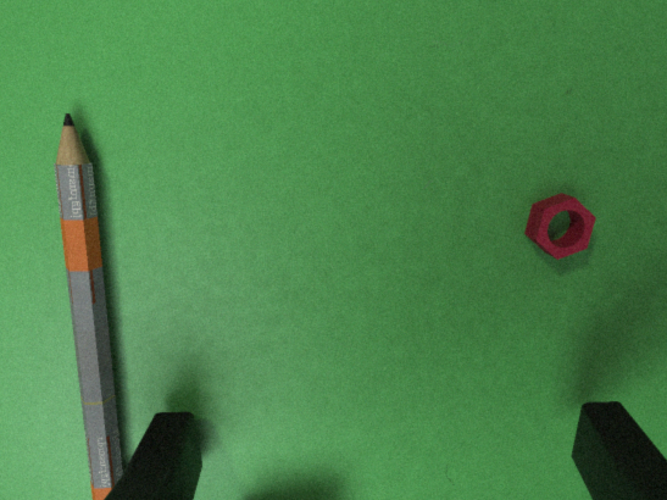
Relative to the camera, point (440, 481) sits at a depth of 6 in.
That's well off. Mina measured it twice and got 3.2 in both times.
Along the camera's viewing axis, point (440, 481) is 3.2 in out.
